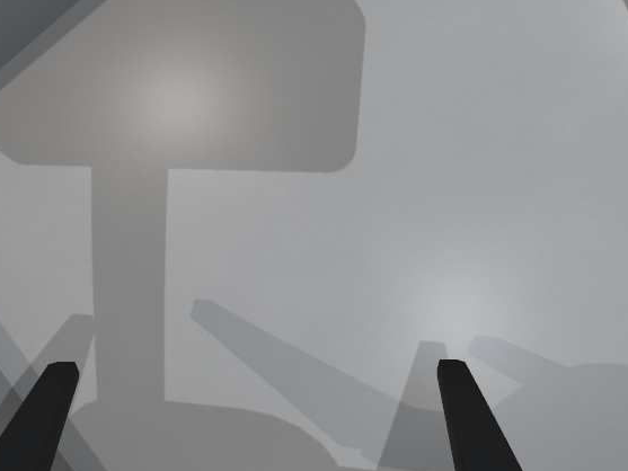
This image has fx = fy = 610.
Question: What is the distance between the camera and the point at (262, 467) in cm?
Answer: About 17 centimetres.

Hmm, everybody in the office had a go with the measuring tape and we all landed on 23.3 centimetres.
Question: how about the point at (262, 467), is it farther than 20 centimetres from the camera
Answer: Yes.

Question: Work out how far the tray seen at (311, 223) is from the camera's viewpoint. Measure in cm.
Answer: About 19.7 centimetres.

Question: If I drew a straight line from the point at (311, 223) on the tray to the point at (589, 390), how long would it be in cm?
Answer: About 10.1 centimetres.

